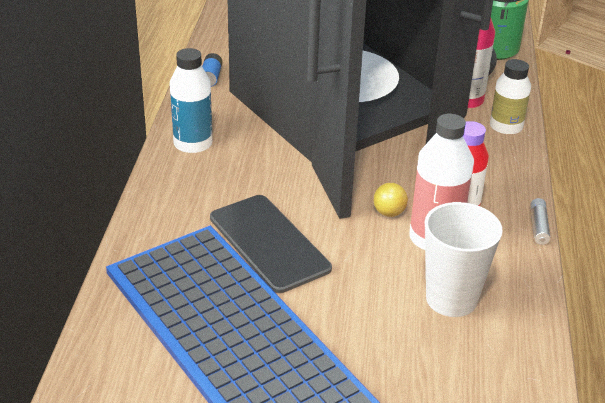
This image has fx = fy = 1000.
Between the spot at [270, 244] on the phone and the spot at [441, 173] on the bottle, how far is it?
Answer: approx. 206 millimetres
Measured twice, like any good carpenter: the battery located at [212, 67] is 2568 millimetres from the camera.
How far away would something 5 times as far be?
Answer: 12840 millimetres
